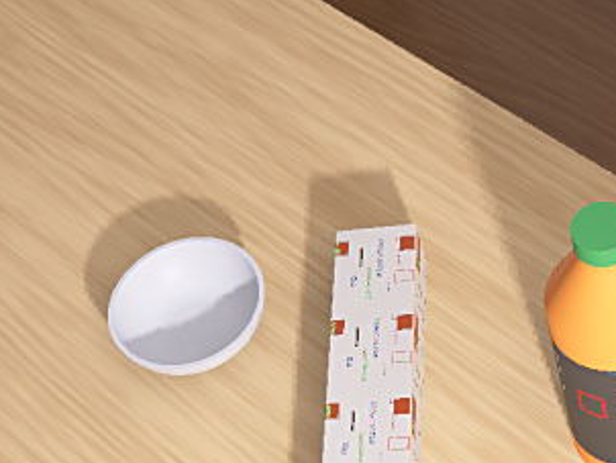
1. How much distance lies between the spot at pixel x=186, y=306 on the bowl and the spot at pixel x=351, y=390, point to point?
approximately 153 millimeters
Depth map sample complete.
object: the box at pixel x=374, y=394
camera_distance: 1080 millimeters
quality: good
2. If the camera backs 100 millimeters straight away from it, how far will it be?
1180 millimeters
